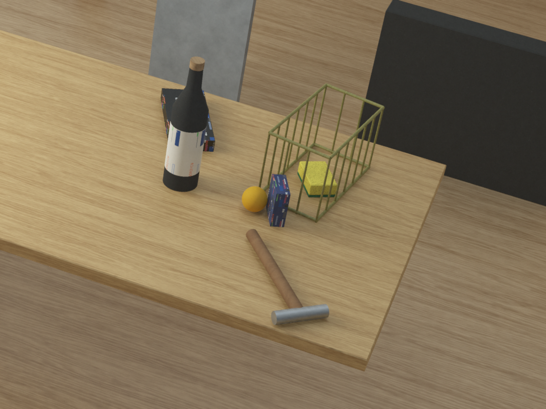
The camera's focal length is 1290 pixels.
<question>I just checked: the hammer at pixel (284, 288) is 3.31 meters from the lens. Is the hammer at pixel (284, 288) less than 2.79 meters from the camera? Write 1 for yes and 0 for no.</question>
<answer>0</answer>
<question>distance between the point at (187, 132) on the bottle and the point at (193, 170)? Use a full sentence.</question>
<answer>Measured point to point, the point at (187, 132) on the bottle and the point at (193, 170) are 0.13 meters apart.</answer>
